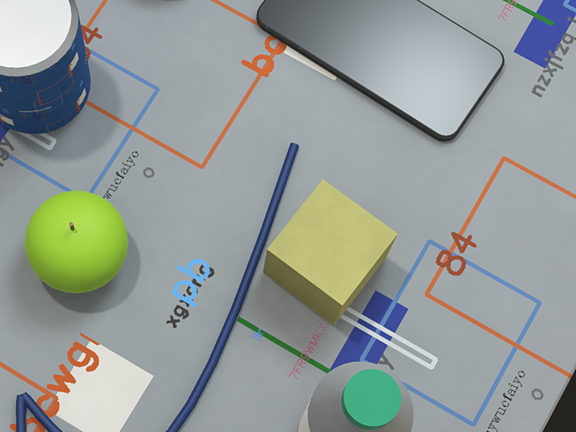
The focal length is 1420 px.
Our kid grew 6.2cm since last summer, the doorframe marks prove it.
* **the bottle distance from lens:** 73.7cm
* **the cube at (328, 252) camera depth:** 87.3cm
